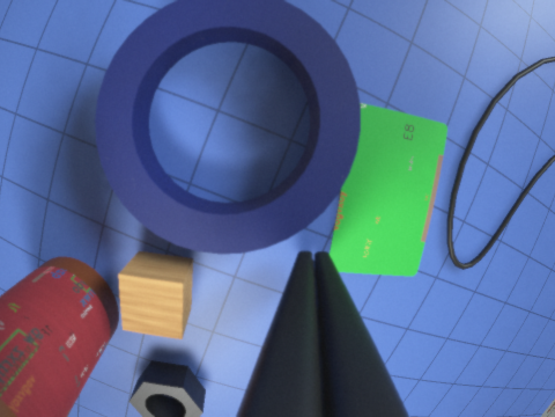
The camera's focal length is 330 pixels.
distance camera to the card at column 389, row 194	16 centimeters
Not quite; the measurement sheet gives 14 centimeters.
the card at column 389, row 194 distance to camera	14 centimeters
